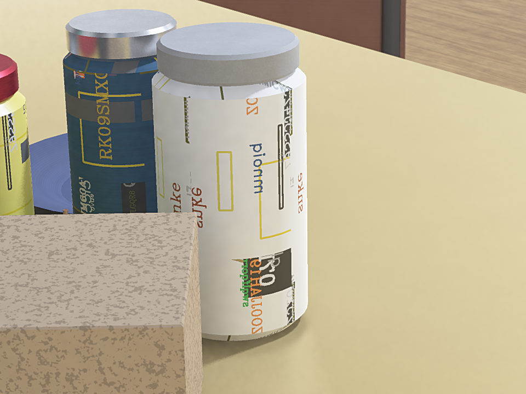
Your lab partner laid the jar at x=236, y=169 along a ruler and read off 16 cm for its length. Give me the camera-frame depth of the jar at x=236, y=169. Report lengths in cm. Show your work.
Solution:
Actual size ≈ 16.0 cm (as stated)
Edge pixels: (228, 22), (231, 340)
Size in pixels = √((231 - 228)² + (340 - 22)²) = 318 px
Focal length ≈ 1450 px
Distance from the camera = focal length · actual size / size in pixels = 1450 · 16.0 / 318 = 73.0 cm
